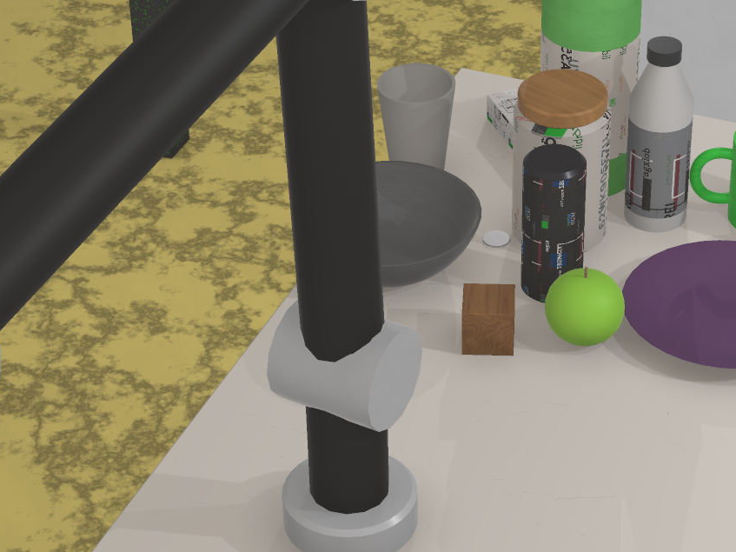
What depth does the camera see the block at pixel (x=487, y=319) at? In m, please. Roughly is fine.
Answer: Its depth is about 2 metres.
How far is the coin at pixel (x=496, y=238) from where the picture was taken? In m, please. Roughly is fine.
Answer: The depth is 2.2 metres.
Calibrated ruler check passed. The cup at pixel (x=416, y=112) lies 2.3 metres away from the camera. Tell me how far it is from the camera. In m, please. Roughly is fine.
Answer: According to the information above, 2.3 metres.
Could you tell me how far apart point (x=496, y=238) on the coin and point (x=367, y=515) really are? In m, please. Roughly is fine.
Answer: Straight line: 0.4 metres.
